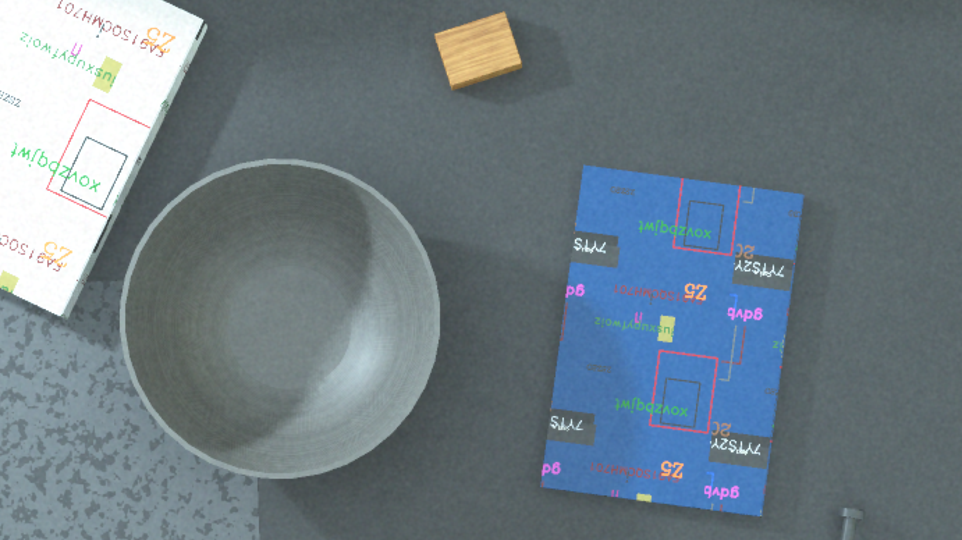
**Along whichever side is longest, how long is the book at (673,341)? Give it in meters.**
Approx. 0.18 m.

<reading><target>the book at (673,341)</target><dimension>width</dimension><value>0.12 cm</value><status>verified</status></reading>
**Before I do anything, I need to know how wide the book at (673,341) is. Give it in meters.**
That 0.12 cm doesn't fit this picture. I'd estimate 0.12 m.

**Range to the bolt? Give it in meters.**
Approx. 1.84 m.

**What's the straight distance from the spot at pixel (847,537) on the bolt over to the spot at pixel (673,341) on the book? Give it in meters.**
Approx. 0.15 m.

